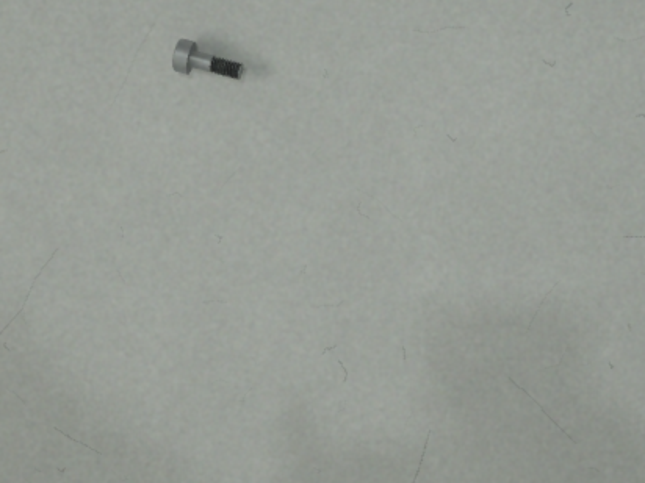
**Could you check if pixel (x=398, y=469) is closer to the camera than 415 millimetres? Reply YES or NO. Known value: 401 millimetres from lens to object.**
YES

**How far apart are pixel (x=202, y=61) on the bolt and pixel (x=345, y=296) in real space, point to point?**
I get 123 millimetres.

